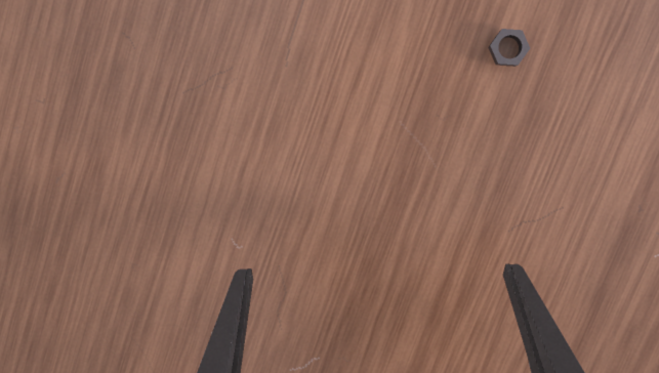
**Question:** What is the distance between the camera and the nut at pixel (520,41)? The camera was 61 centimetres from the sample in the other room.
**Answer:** The camera is 15.8 centimetres from the nut at pixel (520,41).

